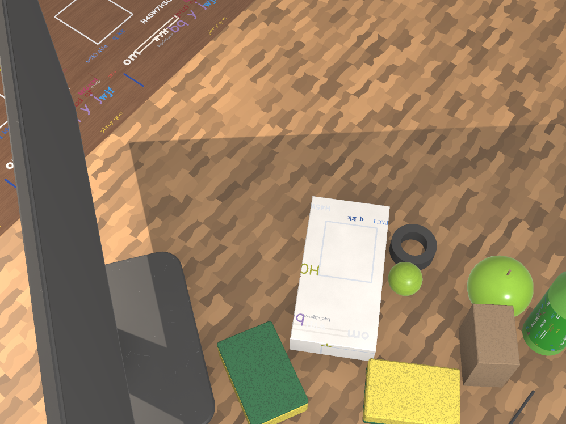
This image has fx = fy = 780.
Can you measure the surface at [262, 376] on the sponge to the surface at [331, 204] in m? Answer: 0.23m
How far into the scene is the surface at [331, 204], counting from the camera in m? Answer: 0.95m
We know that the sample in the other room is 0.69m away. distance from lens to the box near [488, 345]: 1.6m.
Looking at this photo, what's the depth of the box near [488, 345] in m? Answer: 1.6m
